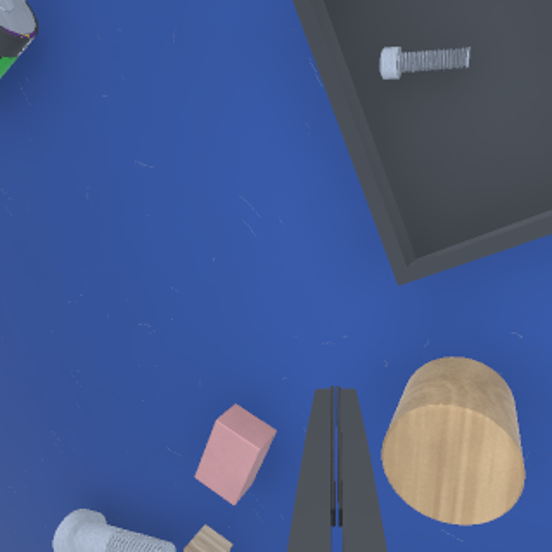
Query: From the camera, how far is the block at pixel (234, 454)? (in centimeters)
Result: 19.6
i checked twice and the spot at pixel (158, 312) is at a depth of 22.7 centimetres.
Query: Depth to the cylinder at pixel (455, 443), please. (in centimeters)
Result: 11.6
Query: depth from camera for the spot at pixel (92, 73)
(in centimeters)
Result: 21.7
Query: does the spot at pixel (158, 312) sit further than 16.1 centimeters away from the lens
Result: yes
